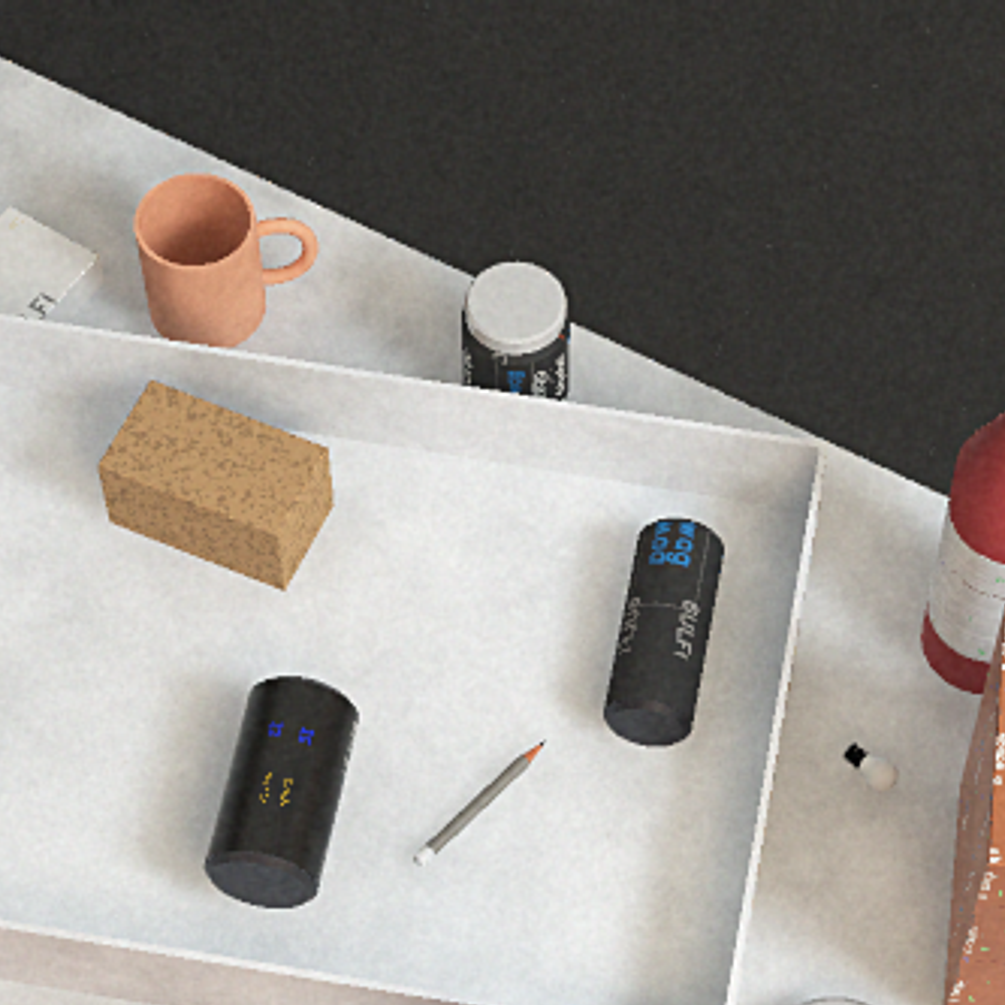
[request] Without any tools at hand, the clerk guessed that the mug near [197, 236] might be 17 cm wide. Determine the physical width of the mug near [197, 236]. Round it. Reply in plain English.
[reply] It measures about 9 cm.
